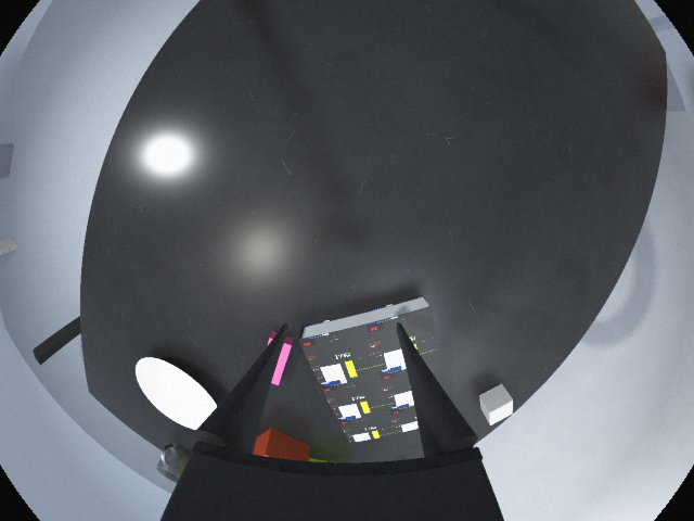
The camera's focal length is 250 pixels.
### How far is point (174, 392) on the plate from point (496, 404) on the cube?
523 millimetres.

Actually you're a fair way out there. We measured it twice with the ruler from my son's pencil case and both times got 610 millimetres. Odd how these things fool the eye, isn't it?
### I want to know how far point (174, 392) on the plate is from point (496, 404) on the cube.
610 millimetres.

